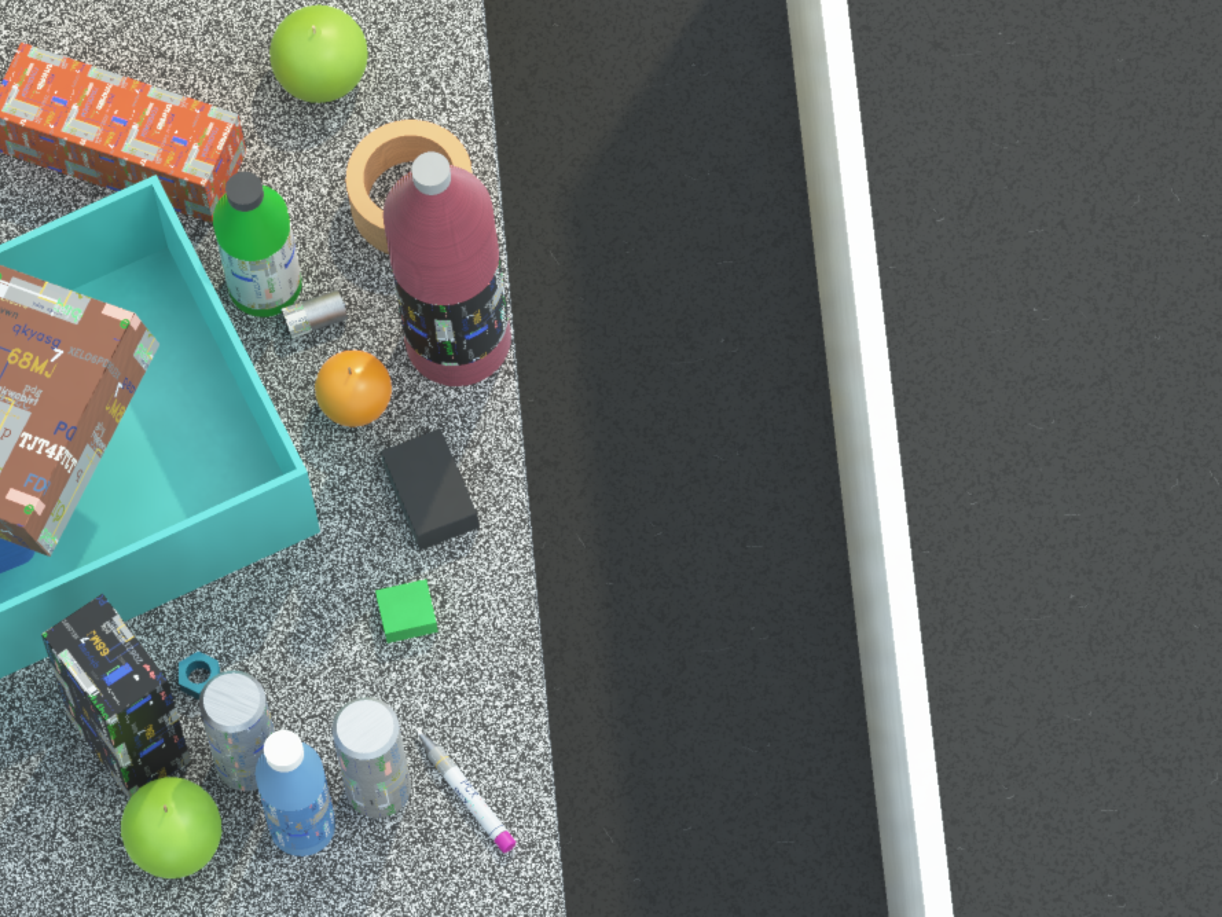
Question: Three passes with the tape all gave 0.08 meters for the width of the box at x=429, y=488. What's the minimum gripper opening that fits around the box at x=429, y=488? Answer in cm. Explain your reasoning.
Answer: Real size ≈ 8.0 cm (as stated)
So the width is 8.0 cm.
